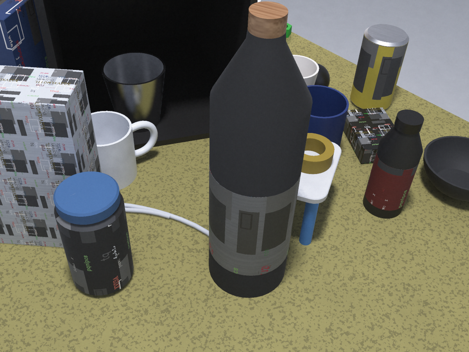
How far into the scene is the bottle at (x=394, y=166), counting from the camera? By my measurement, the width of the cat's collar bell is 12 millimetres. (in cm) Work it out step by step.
Actual size: about 5.0 cm
Edges: (374, 156), (416, 170)
Size in pixels = sqrt((416 - 374)^2 + (170 - 156)^2) = 44 px
Focal length: about 530 px
Distance = focal length * actual size / size in pixels = 530 * 5.0 / 44 = 60.2 cm
